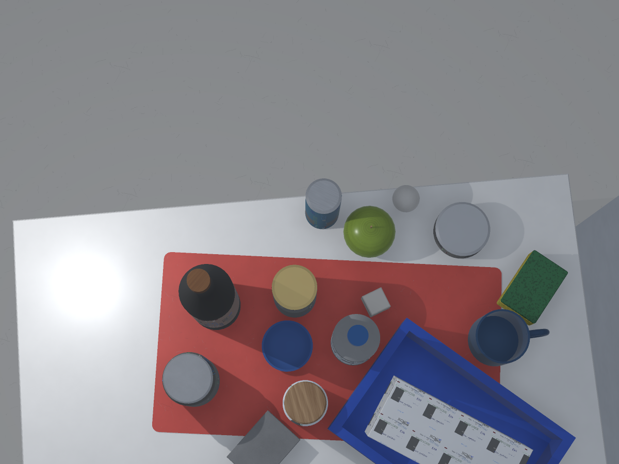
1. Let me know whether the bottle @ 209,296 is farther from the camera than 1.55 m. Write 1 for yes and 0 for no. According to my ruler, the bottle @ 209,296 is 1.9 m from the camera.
1
